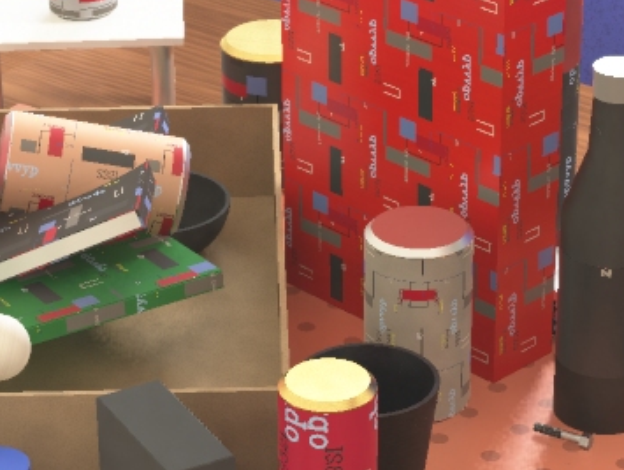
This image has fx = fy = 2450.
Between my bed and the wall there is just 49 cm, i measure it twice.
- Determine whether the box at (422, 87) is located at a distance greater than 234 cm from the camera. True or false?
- False
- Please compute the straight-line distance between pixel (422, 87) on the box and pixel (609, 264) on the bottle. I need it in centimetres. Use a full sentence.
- The straight-line distance between pixel (422, 87) on the box and pixel (609, 264) on the bottle is 17 cm.
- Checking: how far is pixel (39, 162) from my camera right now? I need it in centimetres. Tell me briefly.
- The distance between the lens and pixel (39, 162) is 157 cm.
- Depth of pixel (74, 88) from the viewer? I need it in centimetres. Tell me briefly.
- The depth of pixel (74, 88) is 198 cm.
